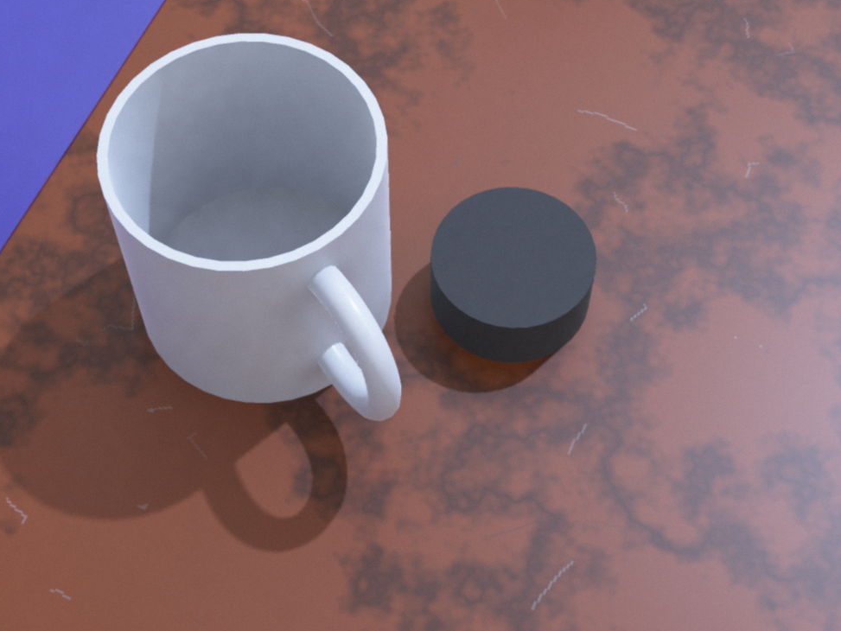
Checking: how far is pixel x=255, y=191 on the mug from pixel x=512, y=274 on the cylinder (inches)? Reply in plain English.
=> The distance from pixel x=255, y=191 on the mug to pixel x=512, y=274 on the cylinder is 3.9 inches.
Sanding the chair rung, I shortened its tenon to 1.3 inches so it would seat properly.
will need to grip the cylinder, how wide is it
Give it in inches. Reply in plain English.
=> The span of the cylinder from edge to edge is 2.1 inches.
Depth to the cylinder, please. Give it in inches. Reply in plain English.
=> Along the camera's viewing axis, the cylinder is 19.6 inches out.
